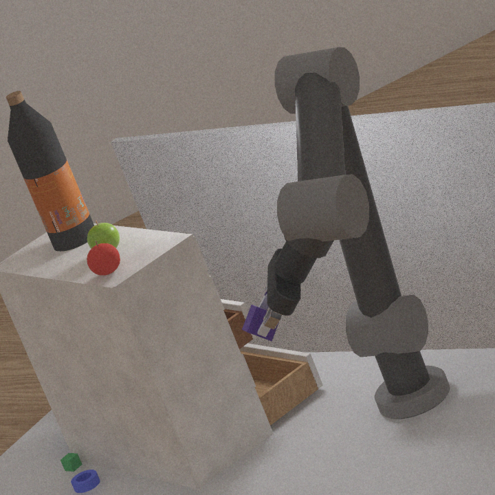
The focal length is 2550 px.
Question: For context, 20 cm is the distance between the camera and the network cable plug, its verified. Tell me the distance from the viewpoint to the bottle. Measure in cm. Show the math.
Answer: True size ≈ 31.9 cm
Edges: (12, 92), (78, 246)
Size in the image = sqrt((78 - 12)^2 + (246 - 92)^2) = 168 px
Distance = focal length * true size / size in the image = 2550 * 31.9 / 168 = 484.2 cm
